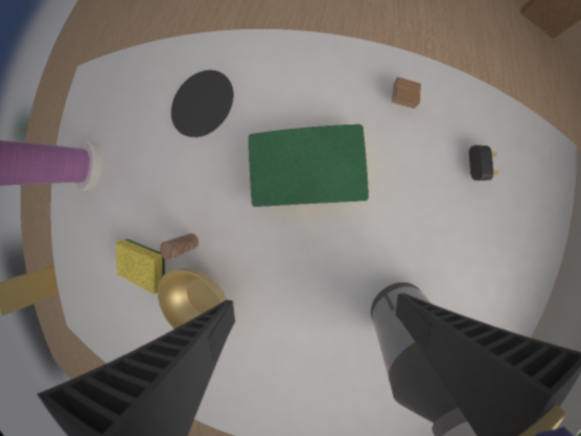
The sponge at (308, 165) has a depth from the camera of 21 cm.
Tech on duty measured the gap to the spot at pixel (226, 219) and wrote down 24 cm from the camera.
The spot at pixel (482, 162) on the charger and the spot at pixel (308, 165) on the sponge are 18 cm apart.
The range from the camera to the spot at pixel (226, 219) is 24 cm.
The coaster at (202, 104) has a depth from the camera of 23 cm.
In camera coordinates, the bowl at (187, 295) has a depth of 26 cm.
